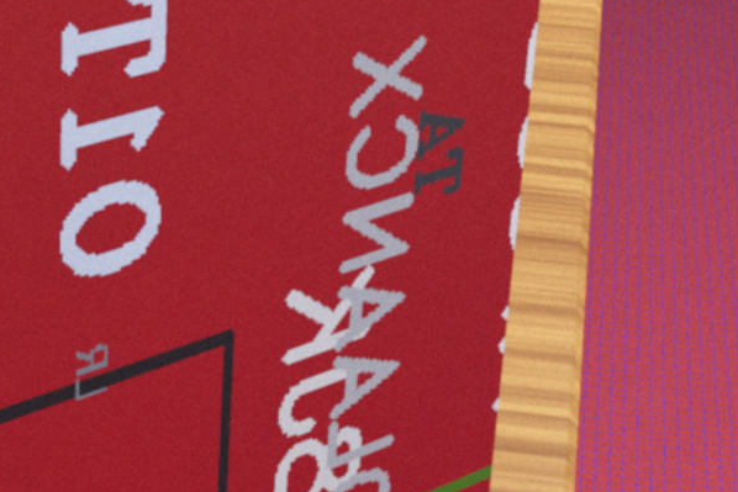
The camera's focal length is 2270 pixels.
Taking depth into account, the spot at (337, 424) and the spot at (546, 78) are 33 centimeters apart.
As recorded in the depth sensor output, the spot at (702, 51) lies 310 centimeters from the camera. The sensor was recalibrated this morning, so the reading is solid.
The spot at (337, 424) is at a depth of 27 centimeters.
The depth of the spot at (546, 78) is 59 centimeters.
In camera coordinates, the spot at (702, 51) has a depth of 310 centimeters.
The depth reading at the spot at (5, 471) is 24 centimeters.
